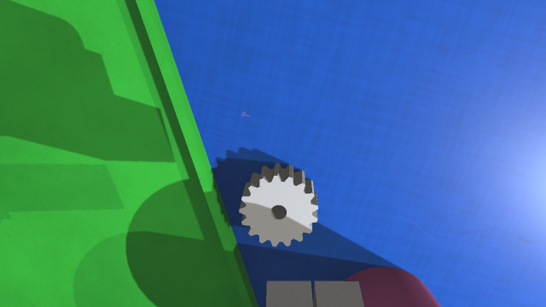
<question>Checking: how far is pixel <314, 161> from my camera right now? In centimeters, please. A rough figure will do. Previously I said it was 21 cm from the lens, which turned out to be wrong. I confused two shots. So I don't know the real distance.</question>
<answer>19 cm.</answer>
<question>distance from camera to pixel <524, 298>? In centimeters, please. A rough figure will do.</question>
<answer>Estimated at 21 cm.</answer>
